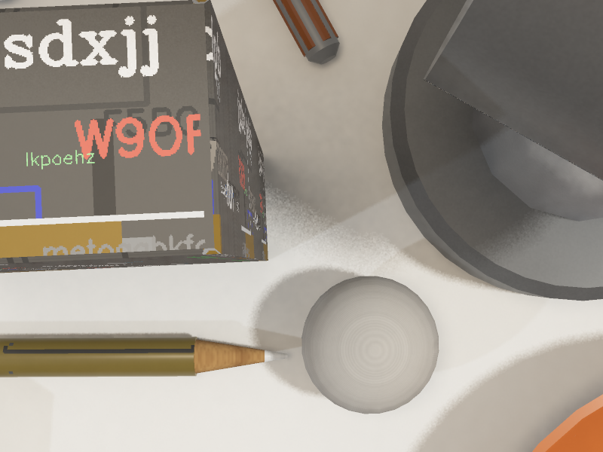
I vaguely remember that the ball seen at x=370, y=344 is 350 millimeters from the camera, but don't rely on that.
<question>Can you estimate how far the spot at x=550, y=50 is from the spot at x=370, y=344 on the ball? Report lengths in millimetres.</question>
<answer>142 millimeters</answer>
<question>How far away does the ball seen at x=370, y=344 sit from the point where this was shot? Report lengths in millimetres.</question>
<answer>262 millimeters</answer>
